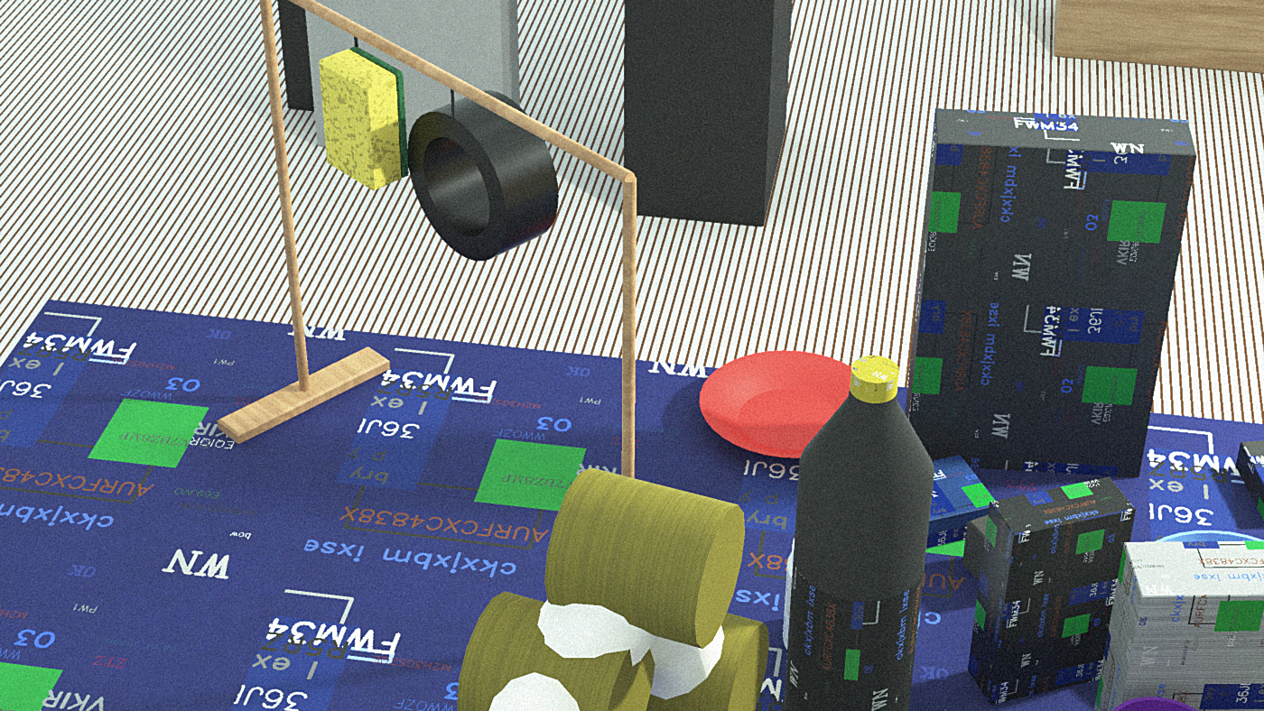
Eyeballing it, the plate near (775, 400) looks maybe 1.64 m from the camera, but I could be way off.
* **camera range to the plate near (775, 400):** 1.85 m
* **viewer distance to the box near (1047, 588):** 1.5 m
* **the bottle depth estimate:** 1.39 m
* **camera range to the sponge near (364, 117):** 1.53 m
